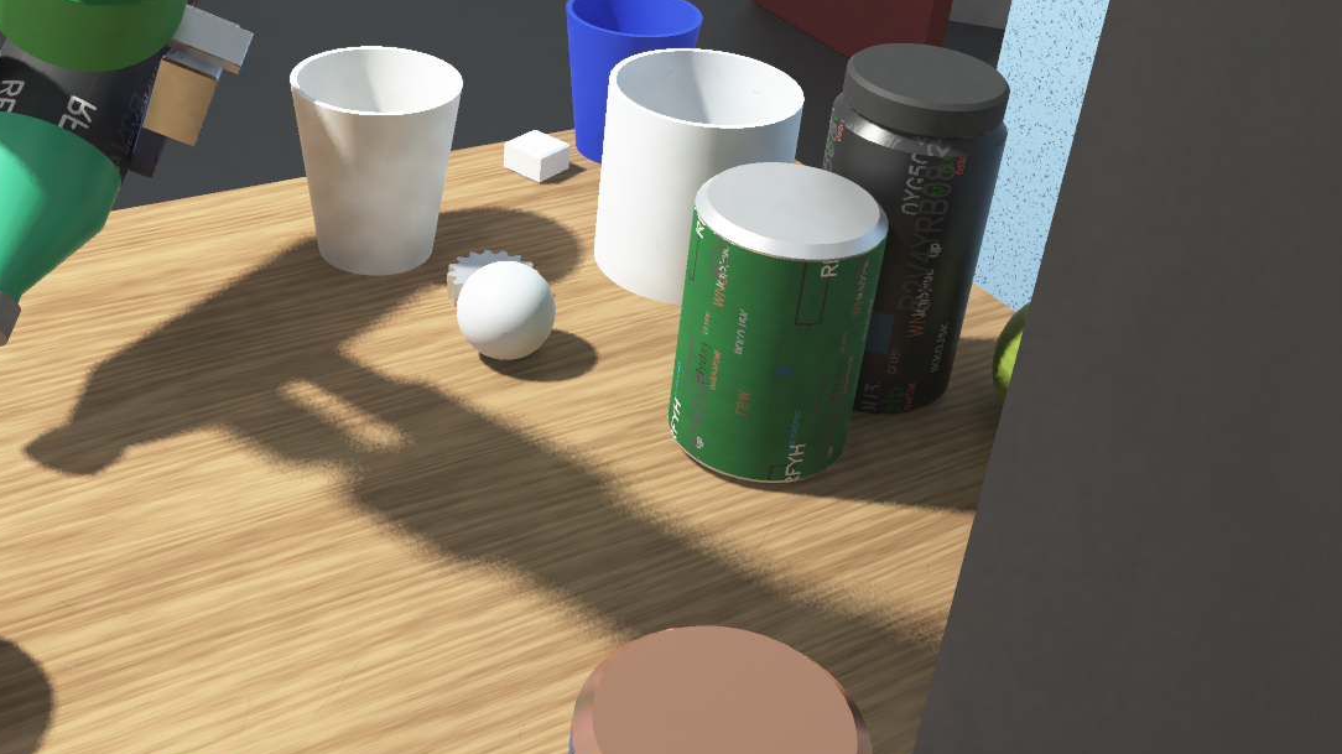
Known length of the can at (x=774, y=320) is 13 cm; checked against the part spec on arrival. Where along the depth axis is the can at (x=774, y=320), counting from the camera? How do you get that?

Physical span ≈ 13.0 cm (your figure)
Edges: (747, 480), (799, 165)
Span in the image = √((799 − 747)² + (480 − 165)²) = 319 px
Focal length ≈ 1500 px
Depth = focal length × physical span ÷ span in the image = 1500 × 13.0 ÷ 319 = 61.1 cm
